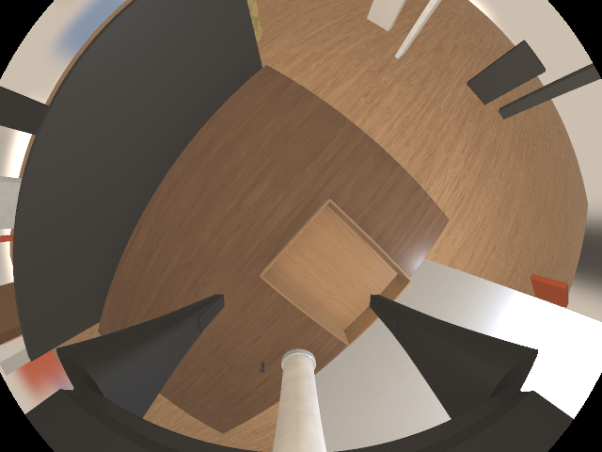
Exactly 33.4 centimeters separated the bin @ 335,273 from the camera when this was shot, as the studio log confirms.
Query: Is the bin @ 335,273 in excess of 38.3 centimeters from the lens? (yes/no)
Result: no
